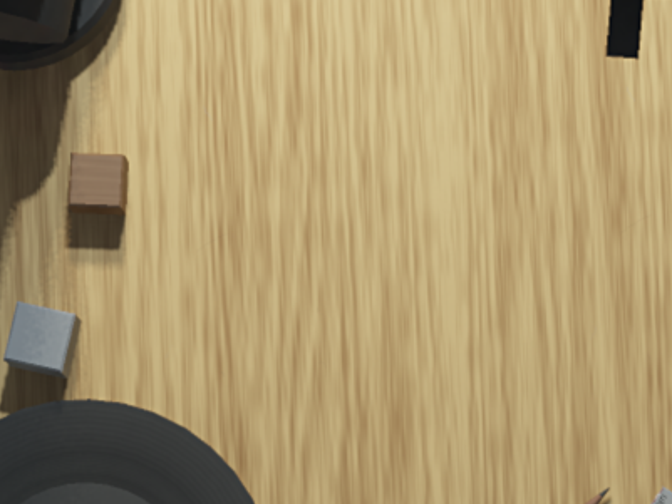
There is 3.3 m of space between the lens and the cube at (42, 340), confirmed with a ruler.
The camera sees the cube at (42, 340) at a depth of 3.3 m.
